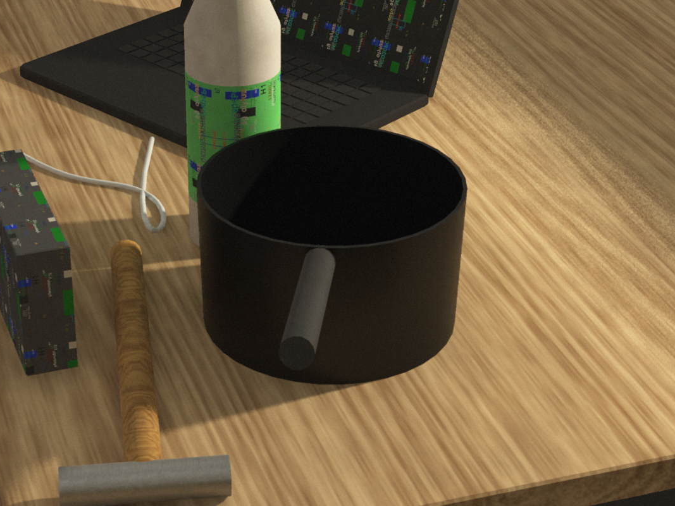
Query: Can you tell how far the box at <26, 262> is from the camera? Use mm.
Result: That's 1165 millimetres.
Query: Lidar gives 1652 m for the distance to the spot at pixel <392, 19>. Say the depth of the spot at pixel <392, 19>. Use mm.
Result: About 1652 millimetres, going by the photo. Is 1652 m a typo?
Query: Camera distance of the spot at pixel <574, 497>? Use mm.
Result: The depth is 1129 millimetres.
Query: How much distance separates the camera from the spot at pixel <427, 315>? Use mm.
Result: I'd estimate 1214 millimetres.
